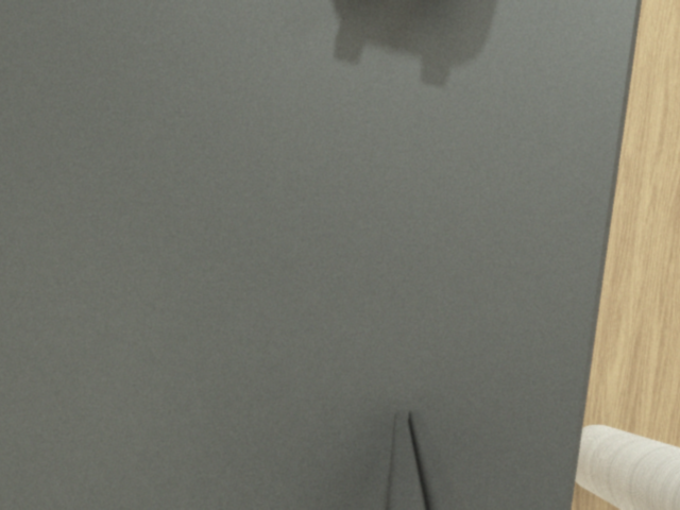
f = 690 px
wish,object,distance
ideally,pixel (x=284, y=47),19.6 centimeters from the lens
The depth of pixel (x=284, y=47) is 17.3 centimeters.
